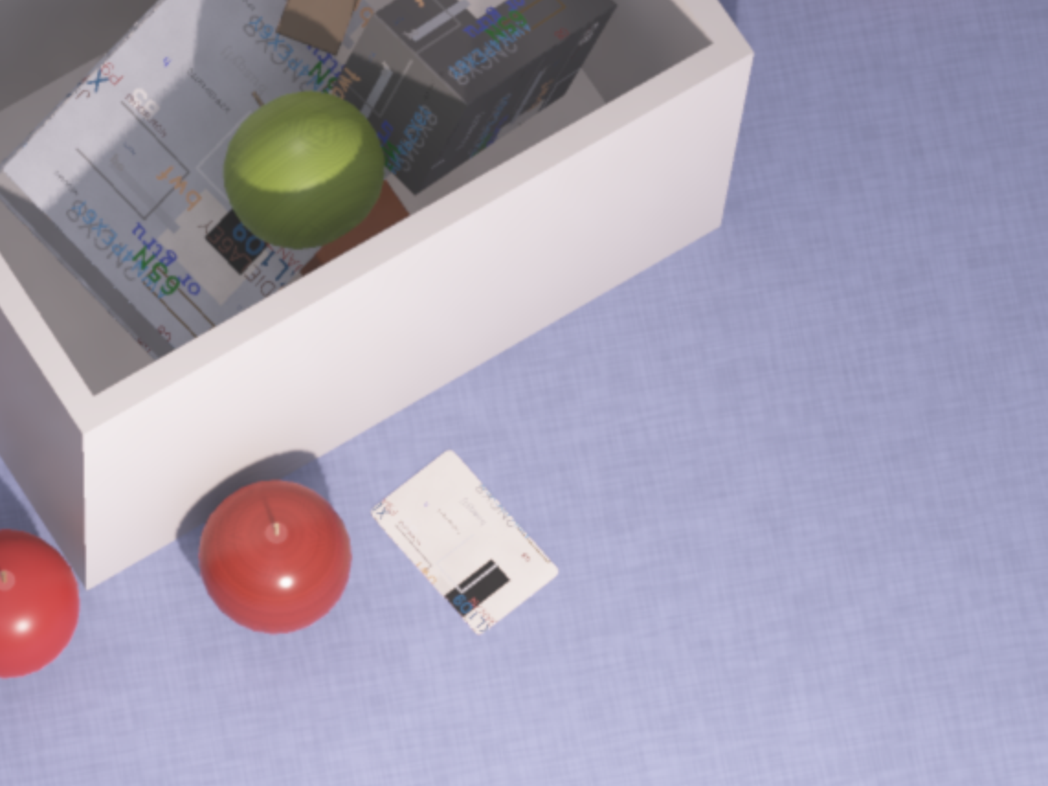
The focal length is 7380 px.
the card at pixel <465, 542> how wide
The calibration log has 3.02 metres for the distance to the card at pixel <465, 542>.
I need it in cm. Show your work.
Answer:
Depth ≈ 302.0 cm (as stated)
Edge pixels: (426, 575), (502, 508)
Size in pixels = √((502 - 426)² + (575 - 508)²) = 101 px
Real size = depth × size in pixels / focal length = 302.0 × 101 / 7380 = 4.1 cm
